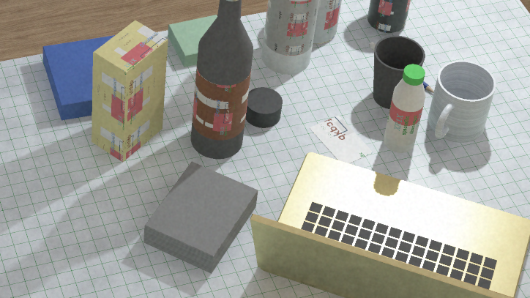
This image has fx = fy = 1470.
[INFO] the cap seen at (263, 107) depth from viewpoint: 2.2m
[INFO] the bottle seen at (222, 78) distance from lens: 2m
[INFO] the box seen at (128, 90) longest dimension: 0.2m
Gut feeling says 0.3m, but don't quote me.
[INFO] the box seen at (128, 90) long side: 0.2m
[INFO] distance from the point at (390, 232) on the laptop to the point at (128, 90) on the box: 0.4m
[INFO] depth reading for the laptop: 2m
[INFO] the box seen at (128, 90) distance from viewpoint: 2m
